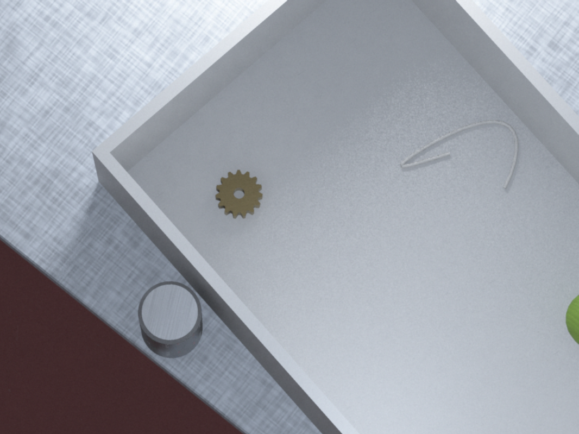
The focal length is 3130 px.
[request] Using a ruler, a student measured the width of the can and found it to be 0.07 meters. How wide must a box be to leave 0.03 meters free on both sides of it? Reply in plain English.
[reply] It works out to 0.13 meters.
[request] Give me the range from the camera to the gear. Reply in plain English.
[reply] The camera sees the gear at a depth of 3.62 meters.
